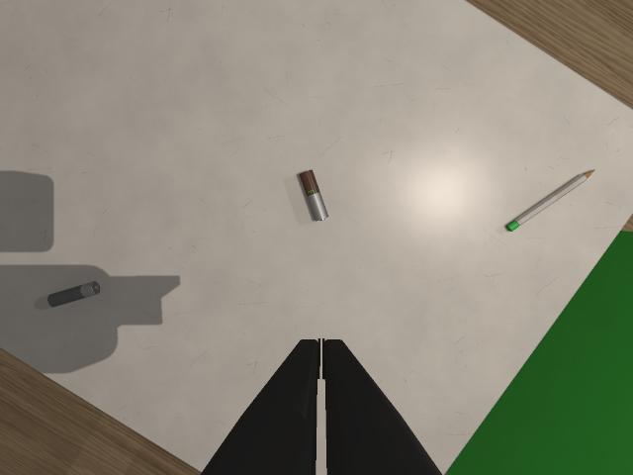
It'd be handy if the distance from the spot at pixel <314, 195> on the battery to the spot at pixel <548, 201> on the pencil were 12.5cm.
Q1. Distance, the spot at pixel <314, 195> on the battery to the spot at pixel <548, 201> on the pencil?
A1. approx 23.1cm

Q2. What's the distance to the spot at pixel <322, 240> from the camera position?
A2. Around 43.2cm.

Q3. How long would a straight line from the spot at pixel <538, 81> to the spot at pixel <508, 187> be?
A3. Roughly 10.5cm in a straight line.

